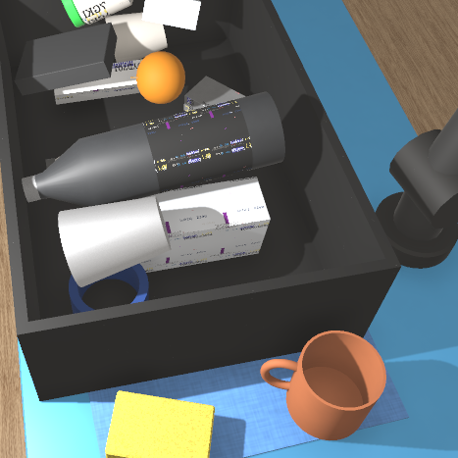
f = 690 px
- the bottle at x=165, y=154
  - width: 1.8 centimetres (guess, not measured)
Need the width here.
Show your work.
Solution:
Depth ≈ 82.0 cm
Edges: (144, 123), (161, 192)
Span in pixels = sqrt((161 - 144)^2 + (192 - 123)^2) = 71 px
Real span = depth * span in pixels / focal length = 82.0 * 71 / 690 = 8.4 cm
